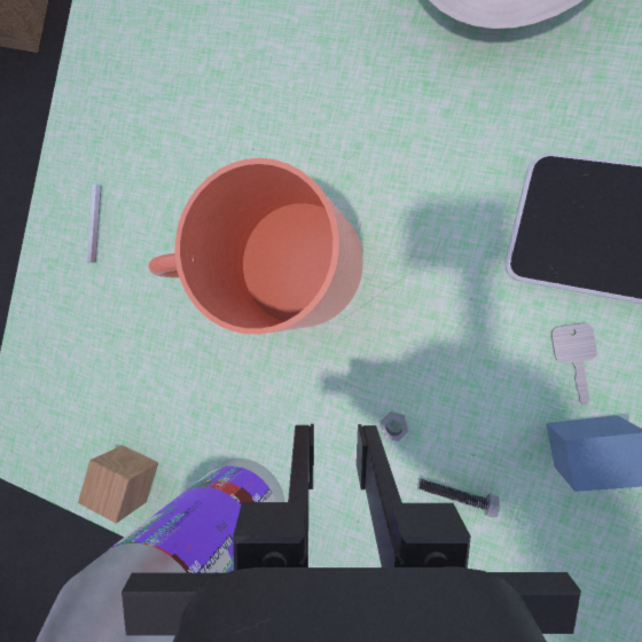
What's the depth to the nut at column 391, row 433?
275 mm
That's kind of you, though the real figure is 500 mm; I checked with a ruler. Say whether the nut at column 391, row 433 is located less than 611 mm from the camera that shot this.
yes
